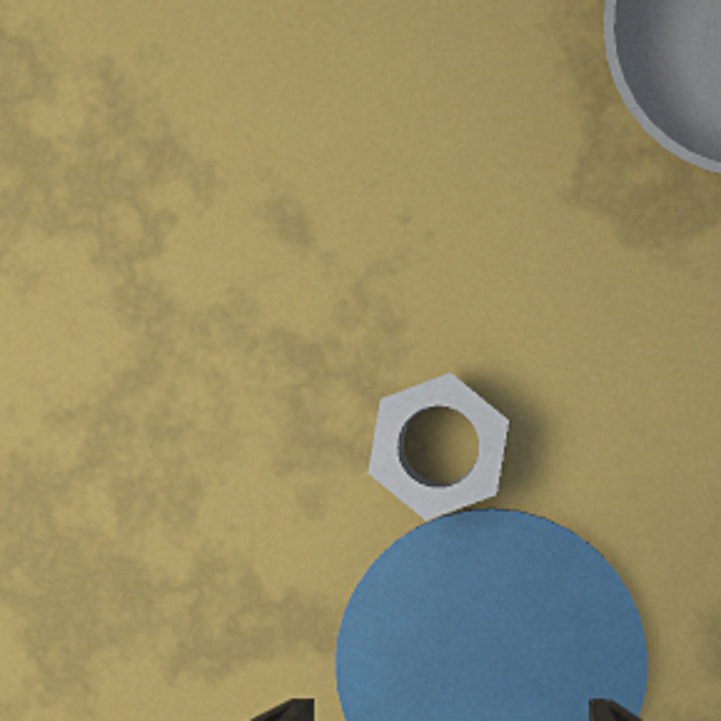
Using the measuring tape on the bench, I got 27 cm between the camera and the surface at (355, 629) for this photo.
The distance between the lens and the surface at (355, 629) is 27 cm.
